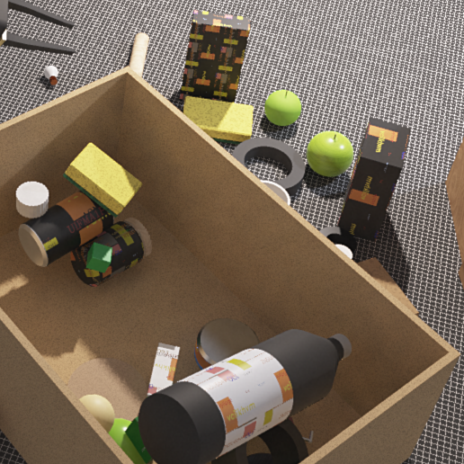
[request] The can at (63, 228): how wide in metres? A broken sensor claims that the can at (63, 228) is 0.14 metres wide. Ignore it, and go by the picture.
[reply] Probably around 0.06 metres.
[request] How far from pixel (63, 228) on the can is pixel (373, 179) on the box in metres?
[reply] 0.46 metres or so.
